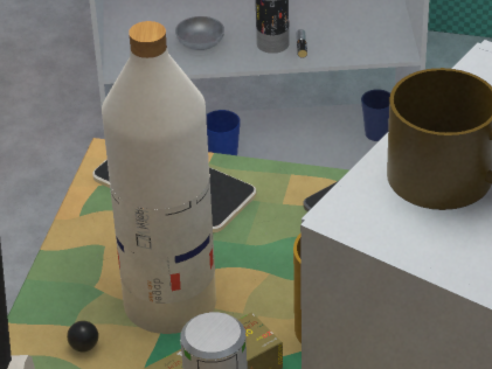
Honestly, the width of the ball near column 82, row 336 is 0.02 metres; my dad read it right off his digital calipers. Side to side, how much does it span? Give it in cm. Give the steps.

True size ~ 2.0 cm, as given
So the width is 2.0 cm.
